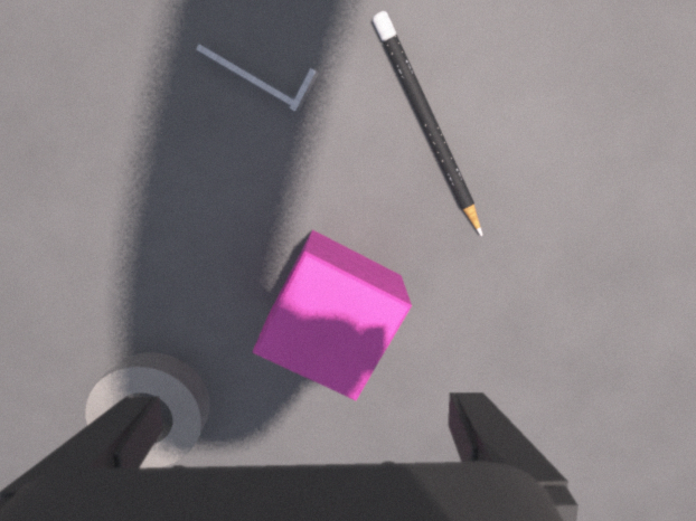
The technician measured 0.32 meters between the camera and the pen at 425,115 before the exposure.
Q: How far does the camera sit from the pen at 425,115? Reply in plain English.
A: Along the camera's viewing axis, the pen at 425,115 is 0.32 meters out.
